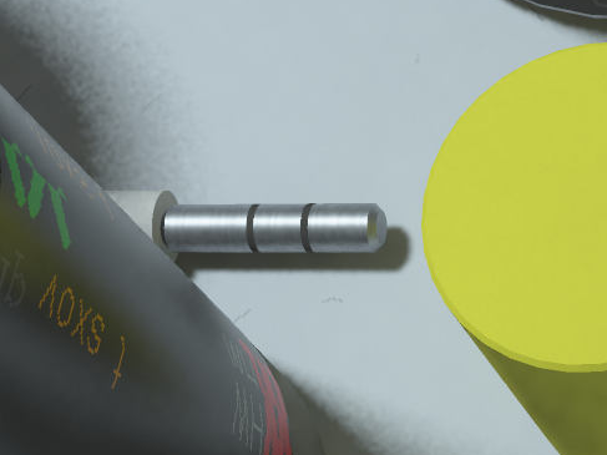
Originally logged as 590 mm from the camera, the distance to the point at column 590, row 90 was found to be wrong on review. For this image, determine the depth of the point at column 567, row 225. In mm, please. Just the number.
275
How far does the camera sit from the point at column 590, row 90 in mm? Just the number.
281
